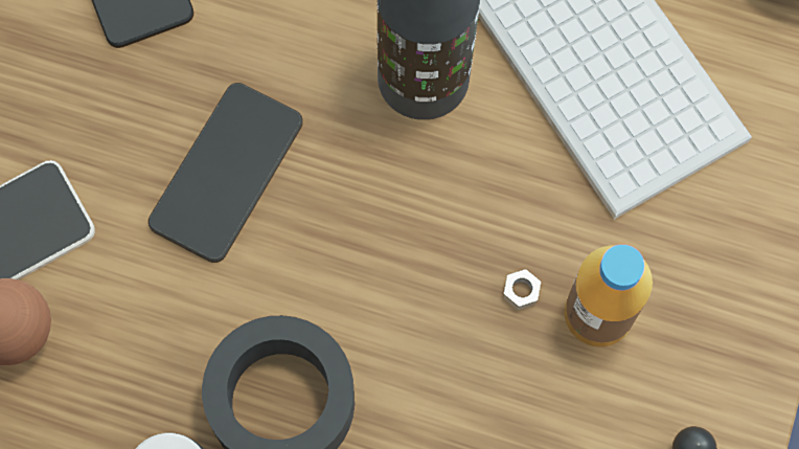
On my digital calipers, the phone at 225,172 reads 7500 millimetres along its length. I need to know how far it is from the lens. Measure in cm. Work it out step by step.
7500 millimetres can't be right, so I'll go by the picture.
Real size: about 14.3 cm
Edge pixels: (181, 246), (269, 97)
Apparent size = sqrt((269 - 181)^2 + (246 - 97)^2) = 173 px
Focal length: about 1600 px
Distance = focal length * real size / apparent size = 1600 * 14.3 / 173 = 132.3 cm
